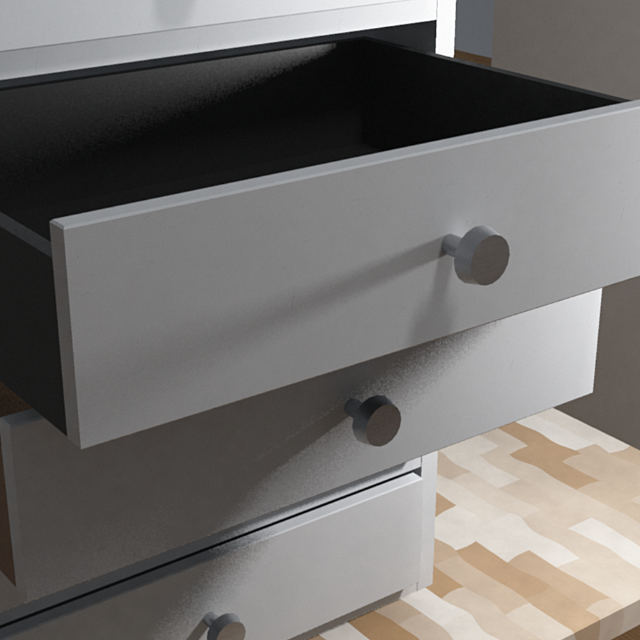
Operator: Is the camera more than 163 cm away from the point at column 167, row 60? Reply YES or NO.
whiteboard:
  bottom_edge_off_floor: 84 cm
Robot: NO
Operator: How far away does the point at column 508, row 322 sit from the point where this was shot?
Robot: 77 cm
